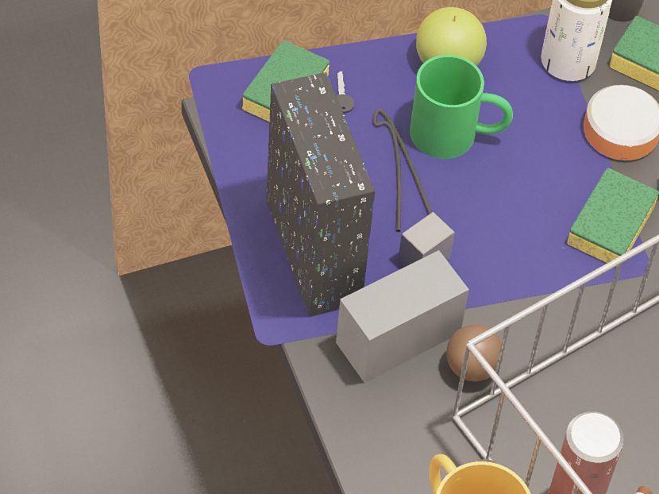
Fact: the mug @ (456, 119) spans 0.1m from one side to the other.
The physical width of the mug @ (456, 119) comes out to 0.1m.
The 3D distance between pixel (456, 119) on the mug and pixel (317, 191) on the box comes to 0.3m.
